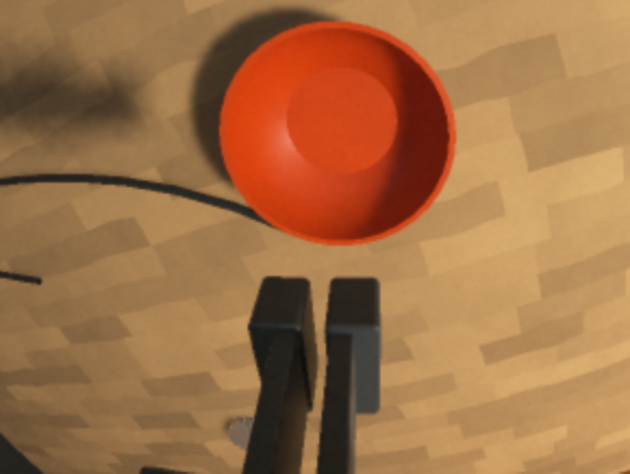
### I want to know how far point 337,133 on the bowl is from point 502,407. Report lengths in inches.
10.3 inches

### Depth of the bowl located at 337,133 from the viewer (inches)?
9 inches

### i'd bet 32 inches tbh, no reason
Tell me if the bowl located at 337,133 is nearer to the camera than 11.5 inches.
yes

